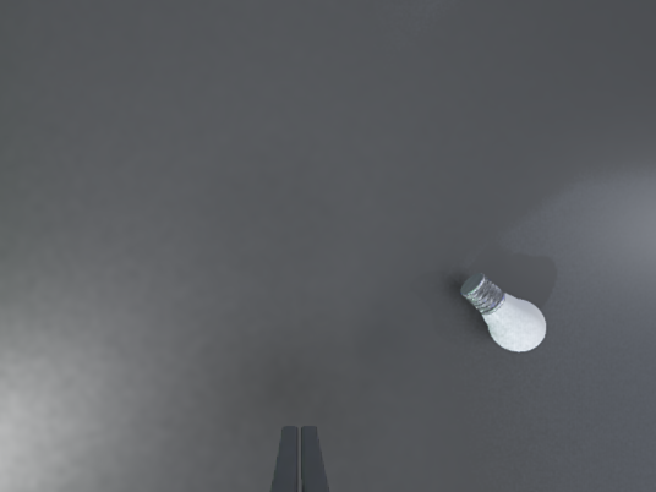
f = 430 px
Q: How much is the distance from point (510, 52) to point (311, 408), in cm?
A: 16.8 cm.
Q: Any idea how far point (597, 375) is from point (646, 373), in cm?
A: 2.3 cm.
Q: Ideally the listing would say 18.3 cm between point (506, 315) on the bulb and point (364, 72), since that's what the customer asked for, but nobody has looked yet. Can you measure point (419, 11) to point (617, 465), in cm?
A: 21.2 cm.
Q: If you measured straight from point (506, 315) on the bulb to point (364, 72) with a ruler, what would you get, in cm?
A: 11 cm.
